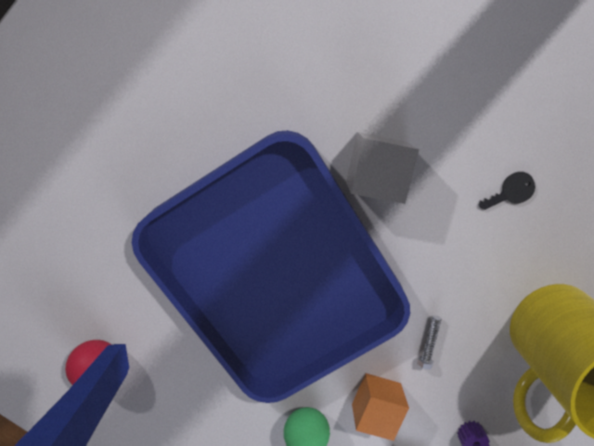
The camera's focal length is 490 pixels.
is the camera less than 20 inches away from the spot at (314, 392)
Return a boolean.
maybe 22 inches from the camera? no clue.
True.
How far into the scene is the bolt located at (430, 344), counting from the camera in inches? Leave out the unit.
16
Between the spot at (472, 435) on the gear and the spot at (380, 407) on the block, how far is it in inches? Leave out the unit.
4
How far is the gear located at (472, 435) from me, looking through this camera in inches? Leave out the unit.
17
